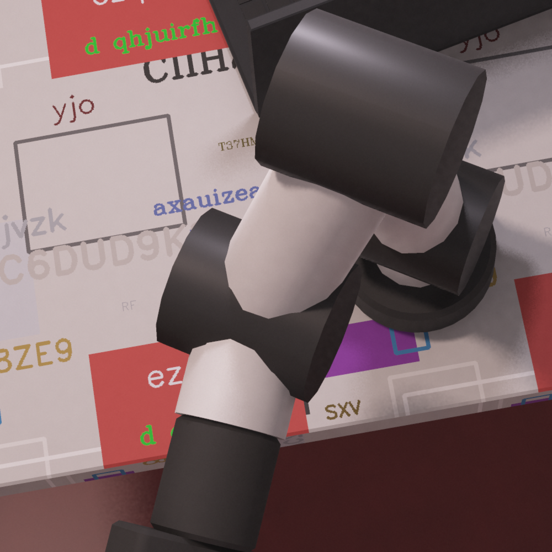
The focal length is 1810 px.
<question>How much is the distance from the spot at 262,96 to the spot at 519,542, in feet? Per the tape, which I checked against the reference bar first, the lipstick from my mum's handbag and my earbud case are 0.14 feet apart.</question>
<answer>2.8 feet</answer>
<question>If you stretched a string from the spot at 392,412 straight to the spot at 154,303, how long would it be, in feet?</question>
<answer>0.6 feet</answer>
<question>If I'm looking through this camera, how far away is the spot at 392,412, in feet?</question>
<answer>4.1 feet</answer>
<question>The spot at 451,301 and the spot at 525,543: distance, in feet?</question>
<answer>2.6 feet</answer>
